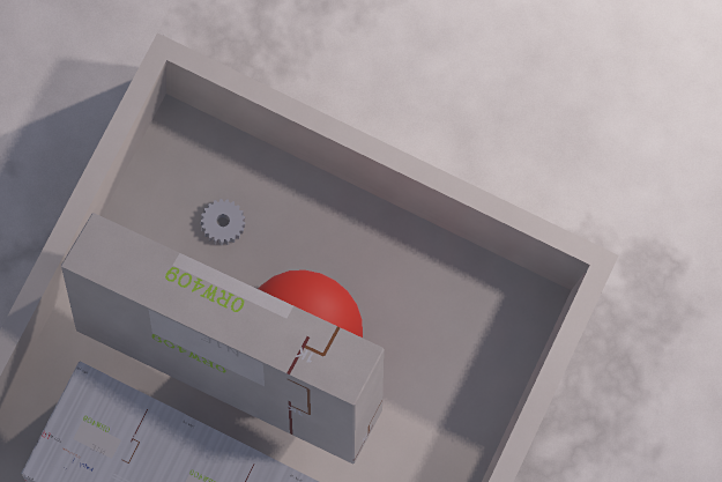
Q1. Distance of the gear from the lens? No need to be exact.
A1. 1.6 meters

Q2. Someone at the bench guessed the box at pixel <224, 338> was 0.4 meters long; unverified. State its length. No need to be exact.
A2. 0.2 meters

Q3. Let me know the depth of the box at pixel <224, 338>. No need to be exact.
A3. 1.4 meters

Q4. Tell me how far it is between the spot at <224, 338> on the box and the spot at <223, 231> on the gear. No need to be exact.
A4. 0.2 meters

